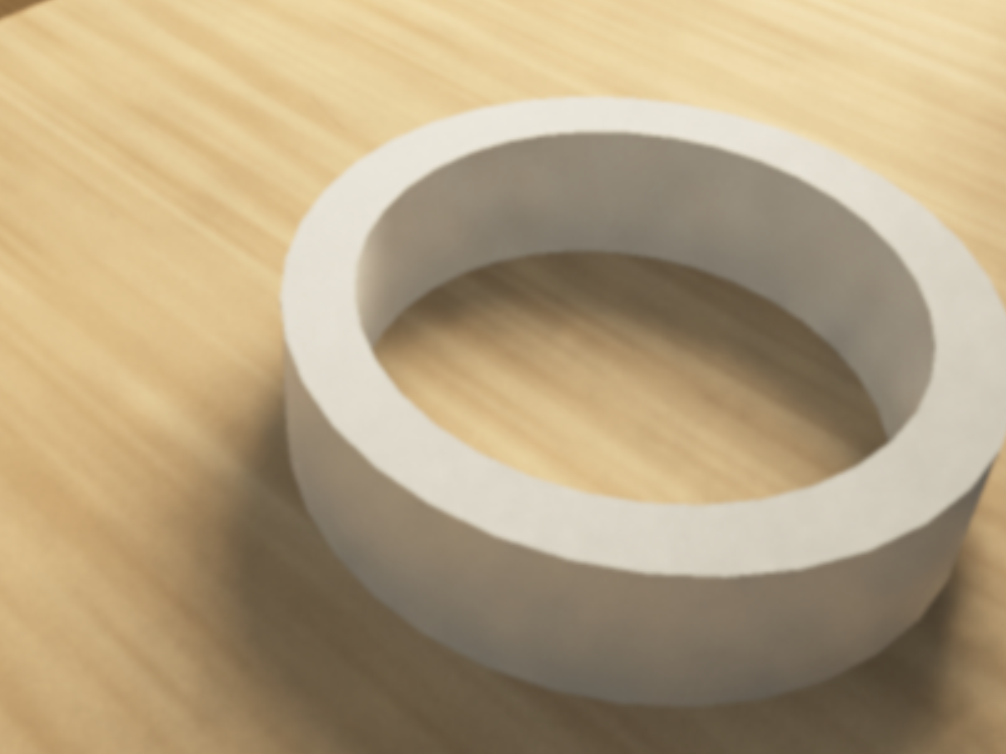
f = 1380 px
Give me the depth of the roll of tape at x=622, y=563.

~14.9 cm

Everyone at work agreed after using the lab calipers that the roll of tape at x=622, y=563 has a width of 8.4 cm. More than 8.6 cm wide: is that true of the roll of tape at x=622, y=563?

no

